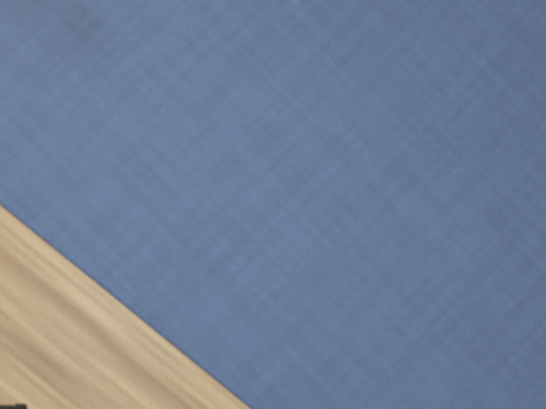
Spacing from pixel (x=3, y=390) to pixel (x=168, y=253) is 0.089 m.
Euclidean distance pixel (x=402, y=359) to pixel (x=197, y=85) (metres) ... 0.153
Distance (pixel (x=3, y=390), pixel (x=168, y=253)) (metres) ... 0.089
